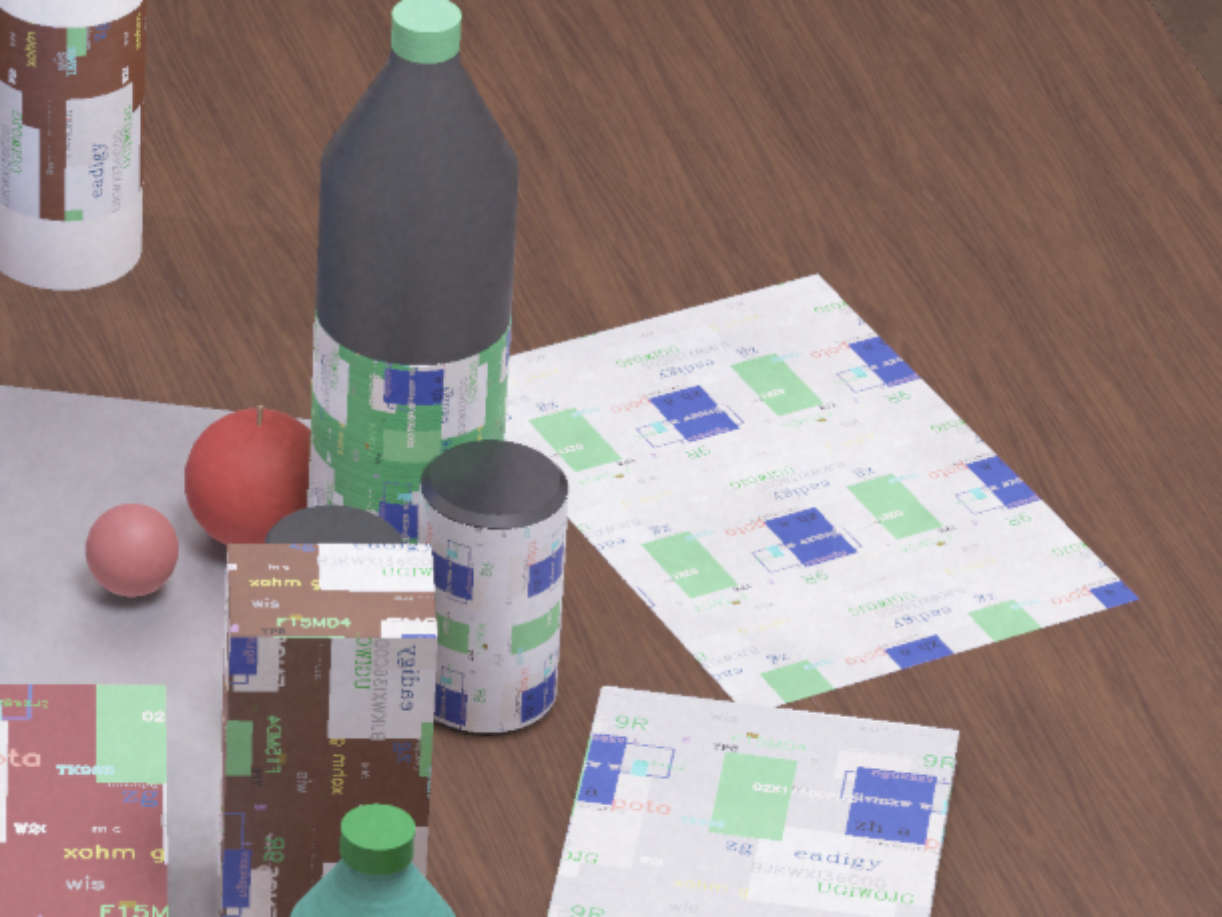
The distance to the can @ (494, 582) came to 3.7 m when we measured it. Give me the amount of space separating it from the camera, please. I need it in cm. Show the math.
Depth ≈ 370.0 cm (your figure)
There's nothing to calculate: the depth is 370.0 cm.
